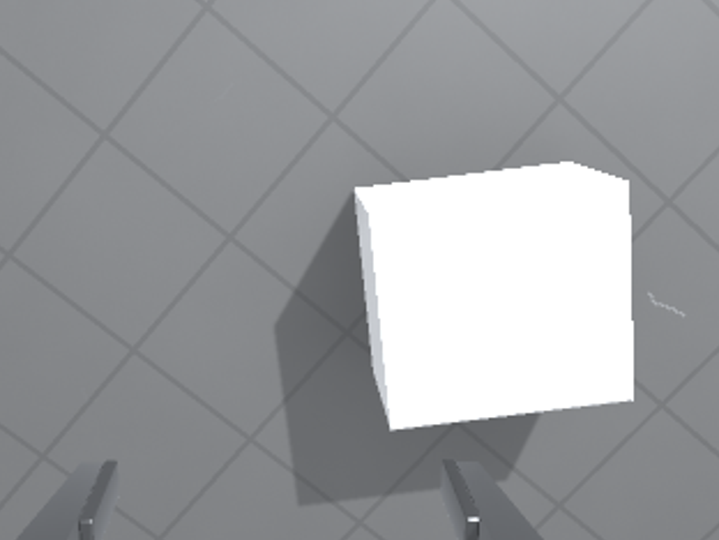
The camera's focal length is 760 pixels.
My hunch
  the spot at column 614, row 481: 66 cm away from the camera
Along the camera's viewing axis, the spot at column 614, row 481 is 19.9 cm out.
